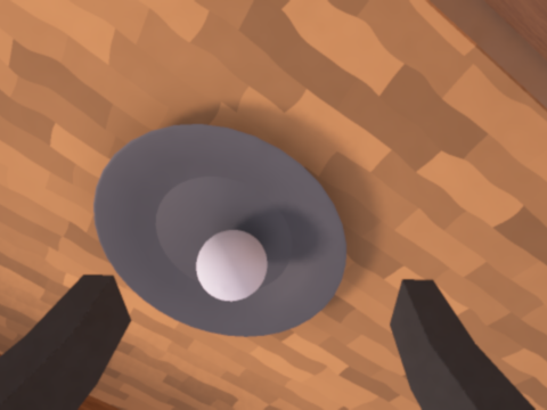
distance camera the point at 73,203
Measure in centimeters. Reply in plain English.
The camera is 34 cm from the point at 73,203.
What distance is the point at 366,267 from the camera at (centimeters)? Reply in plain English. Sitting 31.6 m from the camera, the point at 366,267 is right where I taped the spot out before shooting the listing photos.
31.6 m can't be right. It looks like about 31.6 cm.
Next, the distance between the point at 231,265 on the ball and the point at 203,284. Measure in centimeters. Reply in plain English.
Somewhere around 3.6 cm.
